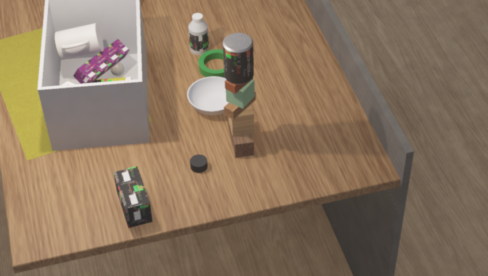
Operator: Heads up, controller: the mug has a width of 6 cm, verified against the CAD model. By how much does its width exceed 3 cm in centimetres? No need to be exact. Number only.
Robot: 3
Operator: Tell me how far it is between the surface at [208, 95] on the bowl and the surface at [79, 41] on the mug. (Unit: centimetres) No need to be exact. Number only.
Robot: 30
